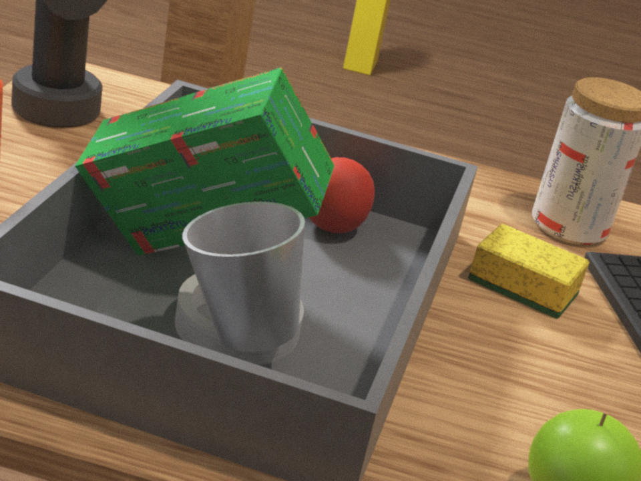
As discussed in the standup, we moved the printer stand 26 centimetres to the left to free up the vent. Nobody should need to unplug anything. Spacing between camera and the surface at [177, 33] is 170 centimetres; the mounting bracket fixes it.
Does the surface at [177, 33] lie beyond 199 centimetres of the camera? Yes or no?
no
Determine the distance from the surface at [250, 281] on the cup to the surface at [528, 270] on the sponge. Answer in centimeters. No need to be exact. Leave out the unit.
23
